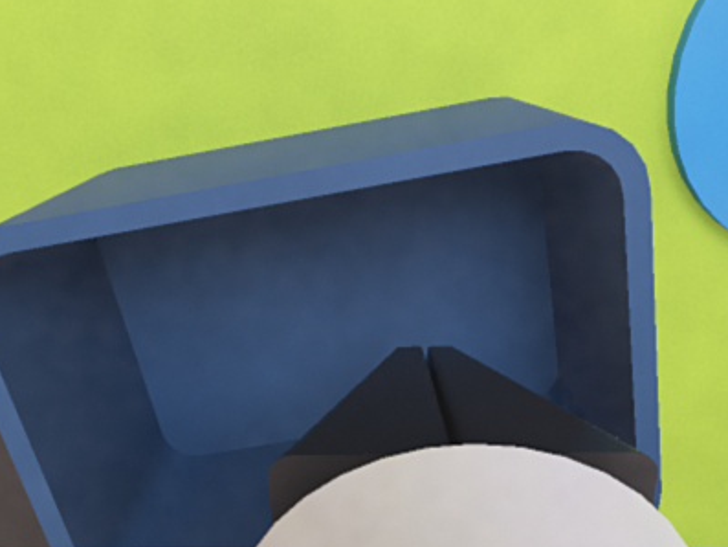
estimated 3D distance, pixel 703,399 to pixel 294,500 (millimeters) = 144
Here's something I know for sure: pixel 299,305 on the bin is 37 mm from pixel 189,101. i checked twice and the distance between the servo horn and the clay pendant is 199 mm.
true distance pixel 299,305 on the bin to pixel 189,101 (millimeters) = 37
